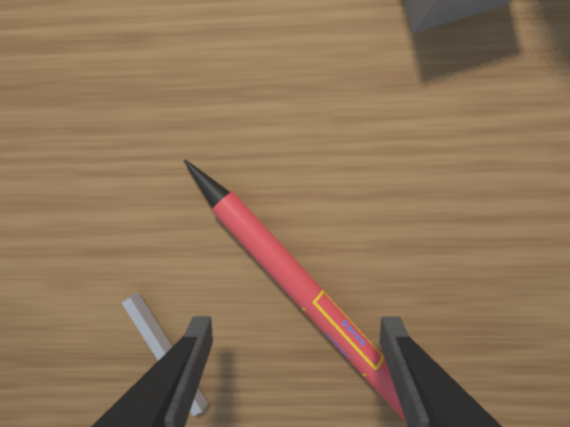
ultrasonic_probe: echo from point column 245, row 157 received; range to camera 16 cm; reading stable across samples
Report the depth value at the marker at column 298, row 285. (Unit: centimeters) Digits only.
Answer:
15.3
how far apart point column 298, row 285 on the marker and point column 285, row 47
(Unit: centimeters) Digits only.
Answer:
9.1
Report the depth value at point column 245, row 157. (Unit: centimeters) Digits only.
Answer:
16
